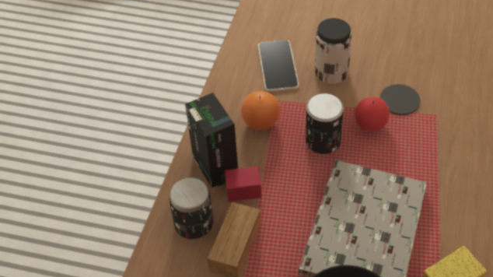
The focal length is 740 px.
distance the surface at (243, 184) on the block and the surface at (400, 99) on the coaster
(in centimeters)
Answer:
Approximately 42 cm.
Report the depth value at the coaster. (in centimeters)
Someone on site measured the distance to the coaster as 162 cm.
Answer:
162 cm.
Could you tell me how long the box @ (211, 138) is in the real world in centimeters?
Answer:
Approximately 18 cm.
